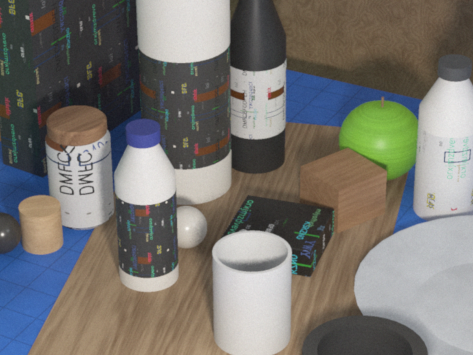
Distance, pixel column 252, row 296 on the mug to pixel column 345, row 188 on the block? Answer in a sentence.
Between pixel column 252, row 296 on the mug and pixel column 345, row 188 on the block, the distance is 22 cm.
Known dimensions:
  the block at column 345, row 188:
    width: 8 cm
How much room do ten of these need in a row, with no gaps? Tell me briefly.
It works out to 80 cm.
